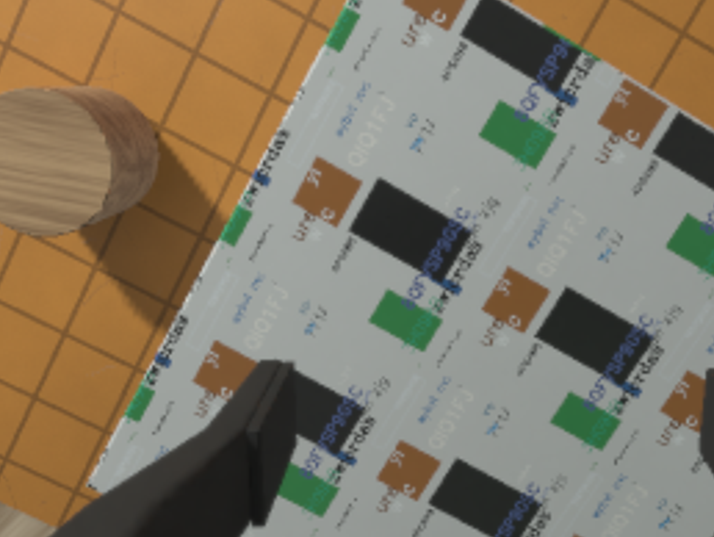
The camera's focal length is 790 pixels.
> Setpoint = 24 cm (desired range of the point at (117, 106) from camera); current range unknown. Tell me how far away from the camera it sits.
26.6 cm.
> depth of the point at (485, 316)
18.2 cm.
